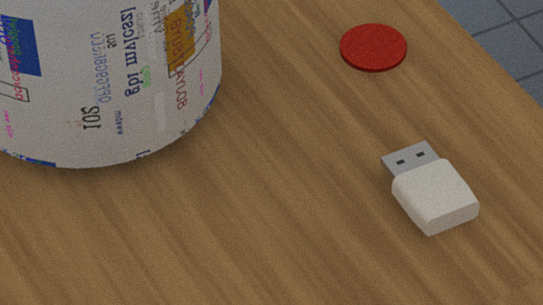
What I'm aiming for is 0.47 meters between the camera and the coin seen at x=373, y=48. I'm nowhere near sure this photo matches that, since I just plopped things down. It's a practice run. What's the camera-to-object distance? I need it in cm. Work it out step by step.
True size ≈ 1.9 cm
Edges: (340, 48), (406, 48)
Size in the image = 406 - 340 = 66 px
Focal length ≈ 1660 px
Distance = focal length × true size / size in the image = 1660 × 1.9 / 66 = 47.8 cm
